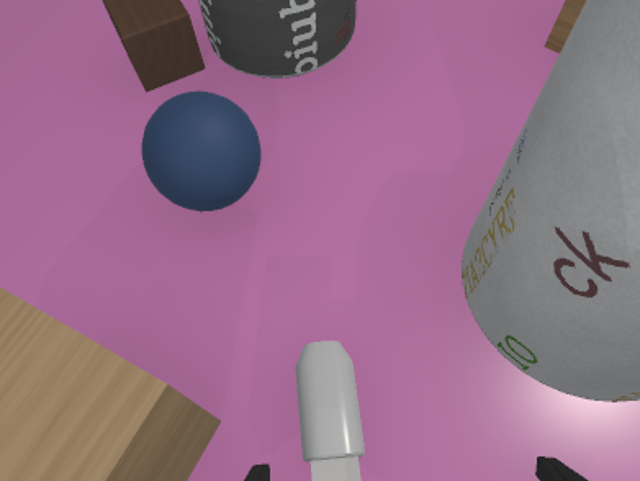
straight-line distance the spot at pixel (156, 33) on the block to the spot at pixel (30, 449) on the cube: 15.6 cm
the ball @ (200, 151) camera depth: 14.3 cm
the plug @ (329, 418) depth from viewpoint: 12.6 cm
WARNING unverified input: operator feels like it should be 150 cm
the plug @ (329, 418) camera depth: 12.6 cm
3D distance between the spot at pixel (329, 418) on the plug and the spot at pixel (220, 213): 8.5 cm
